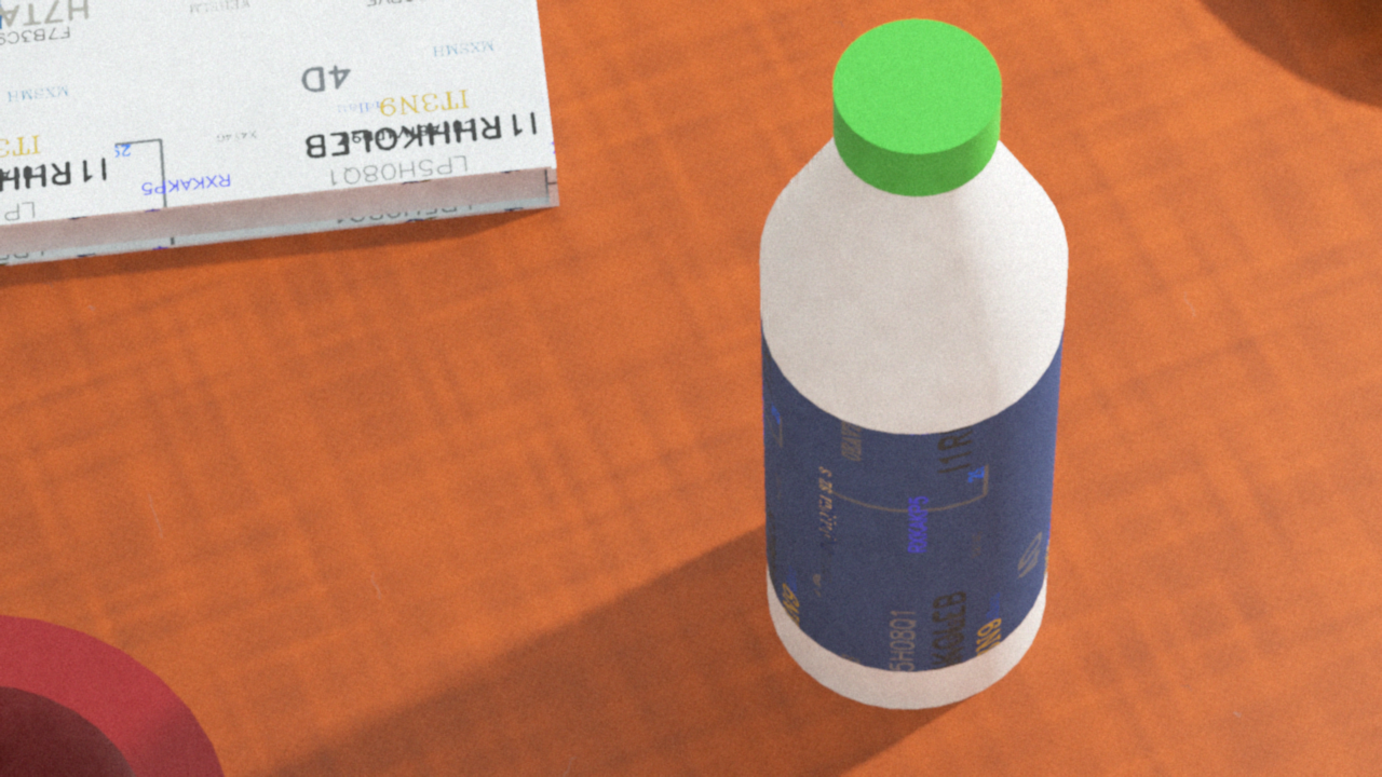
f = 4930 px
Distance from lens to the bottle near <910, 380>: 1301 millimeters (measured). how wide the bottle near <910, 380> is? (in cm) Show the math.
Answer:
Depth ~ 130.1 cm (from the question)
Opposite edges: (761, 364), (1060, 364)
Apparent span = 1060 - 761 = 299 px
Real span = depth * apparent span / focal length = 130.1 * 299 / 4930 = 7.9 cm
